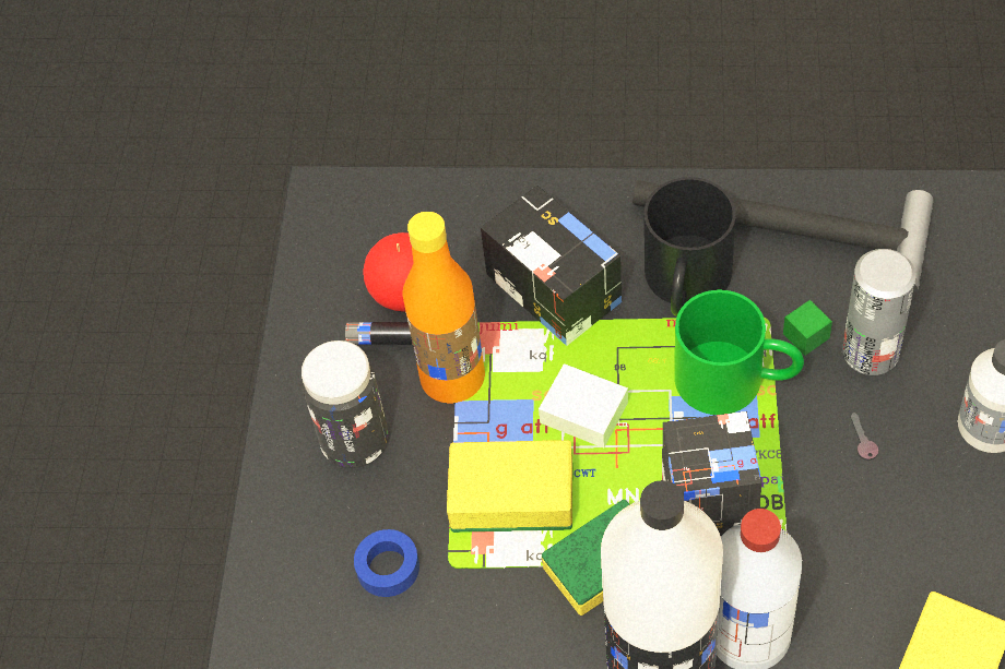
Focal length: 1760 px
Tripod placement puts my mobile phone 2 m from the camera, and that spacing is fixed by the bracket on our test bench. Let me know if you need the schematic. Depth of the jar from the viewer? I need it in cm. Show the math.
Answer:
True size: about 6.0 cm
Edge pixels: (310, 414), (378, 393)
Apparent size = sqrt((378 - 310)^2 + (414 - 393)^2) = 71 px
Depth = focal length * true size / apparent size = 1760 * 6.0 / 71 = 148.7 cm
